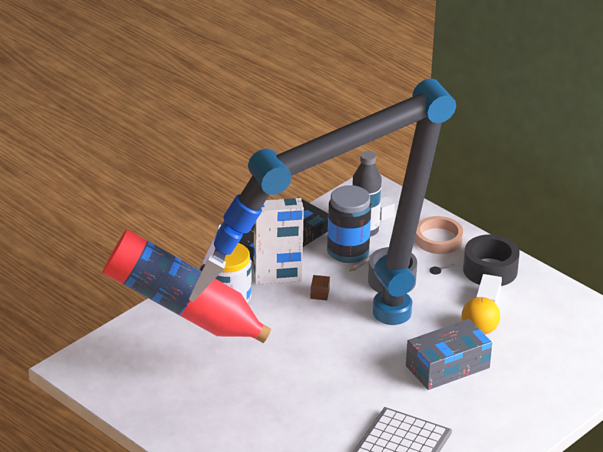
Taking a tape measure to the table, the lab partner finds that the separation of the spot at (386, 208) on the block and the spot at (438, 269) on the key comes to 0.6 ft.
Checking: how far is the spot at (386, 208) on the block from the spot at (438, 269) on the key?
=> 0.6 ft.
